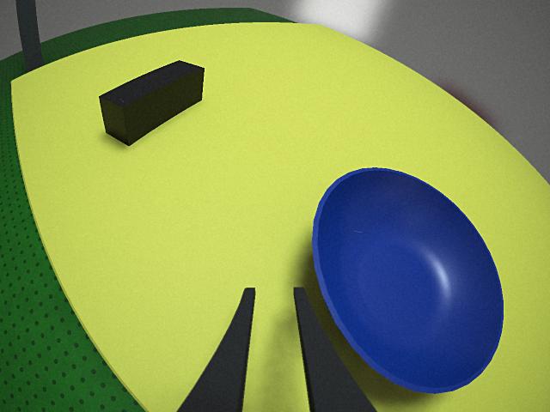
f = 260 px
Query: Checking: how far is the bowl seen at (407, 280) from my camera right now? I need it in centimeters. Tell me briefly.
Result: 16.9 cm.
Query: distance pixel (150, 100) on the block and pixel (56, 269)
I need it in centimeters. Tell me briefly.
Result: 15.2 cm or so.
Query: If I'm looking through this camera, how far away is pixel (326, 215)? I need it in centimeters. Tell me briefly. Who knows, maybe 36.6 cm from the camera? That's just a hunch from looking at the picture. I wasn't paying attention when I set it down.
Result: About 15.3 cm.
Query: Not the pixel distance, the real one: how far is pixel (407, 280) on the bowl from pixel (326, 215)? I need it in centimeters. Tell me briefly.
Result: roughly 8.5 cm
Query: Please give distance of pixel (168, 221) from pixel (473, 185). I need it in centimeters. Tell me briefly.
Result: Straight line: 38.6 cm.
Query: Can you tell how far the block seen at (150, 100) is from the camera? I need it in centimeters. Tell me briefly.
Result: The camera is 19.2 cm from the block seen at (150, 100).
